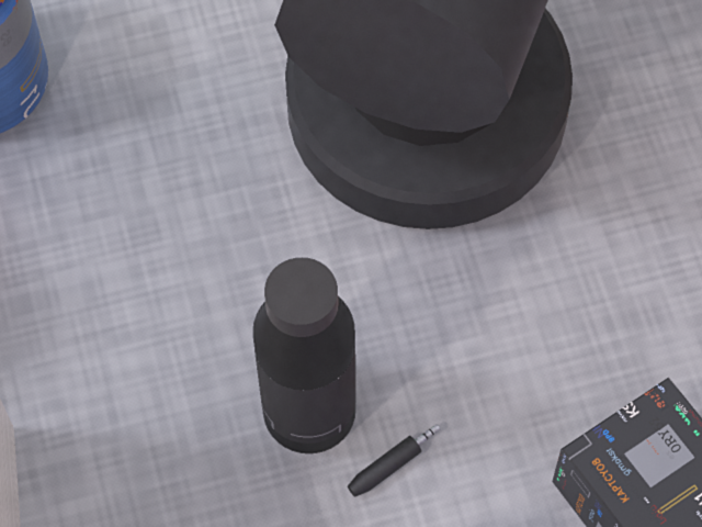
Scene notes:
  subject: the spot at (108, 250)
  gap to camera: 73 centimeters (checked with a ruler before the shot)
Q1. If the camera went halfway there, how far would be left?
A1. 36.5 centimeters

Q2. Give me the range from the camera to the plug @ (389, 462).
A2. 68.8 centimeters

